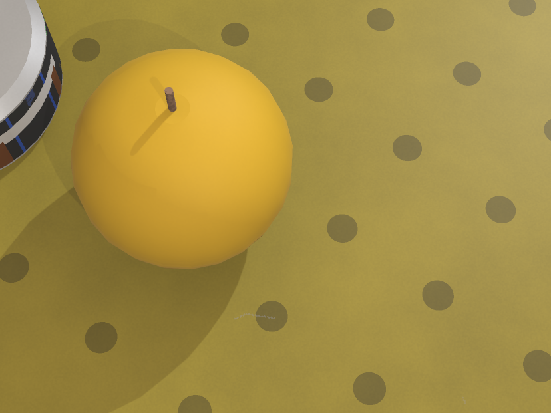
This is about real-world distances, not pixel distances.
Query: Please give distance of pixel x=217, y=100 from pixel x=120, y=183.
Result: Estimated: 1.5 inches.
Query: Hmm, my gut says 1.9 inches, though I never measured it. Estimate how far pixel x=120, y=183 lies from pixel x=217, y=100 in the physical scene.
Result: Just about 1.5 inches.
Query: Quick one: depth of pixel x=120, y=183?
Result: Looks like 10.6 inches.
